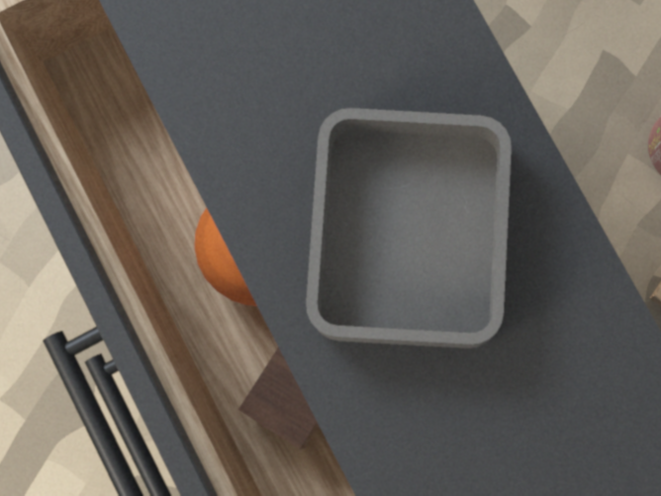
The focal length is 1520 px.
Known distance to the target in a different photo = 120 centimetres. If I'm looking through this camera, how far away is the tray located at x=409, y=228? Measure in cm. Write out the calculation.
Physical span: about 8.6 cm
Edges: (311, 222), (506, 233)
Apparent span = sqrt((506 - 311)^2 + (233 - 222)^2) = 195 px
Distance from the camera = focal length * physical span / apparent span = 1520 * 8.6 / 195 = 67.0 cm
